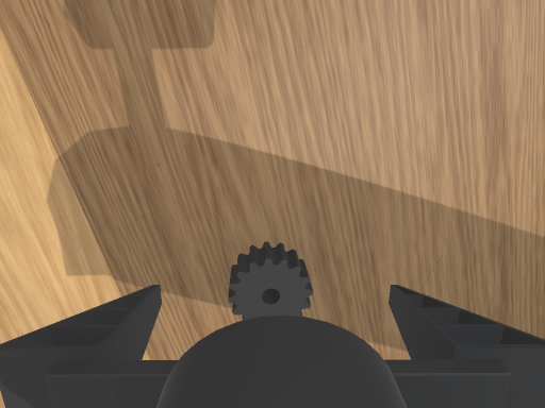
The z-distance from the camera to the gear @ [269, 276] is 164 mm.
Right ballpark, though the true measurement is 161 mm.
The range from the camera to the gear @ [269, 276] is 161 mm.
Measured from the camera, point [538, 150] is 168 mm away.
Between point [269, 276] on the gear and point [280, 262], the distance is 9 mm.
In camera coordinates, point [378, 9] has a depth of 144 mm.
